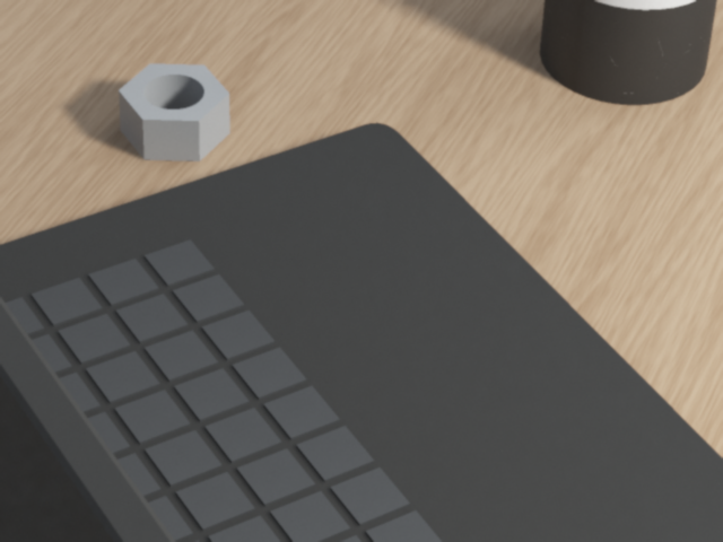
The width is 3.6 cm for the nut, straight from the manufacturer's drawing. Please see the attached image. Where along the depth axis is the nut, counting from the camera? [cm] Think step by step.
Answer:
Physical span = 3.6 cm (given)
Edge pixels: (120, 112), (228, 112)
Span in pixels = 228 − 120 = 108 px
Focal length ≈ 2270 px
Distance from the camera = focal length × physical span / span in pixels = 2270 × 3.6 / 108 = 75.7 cm
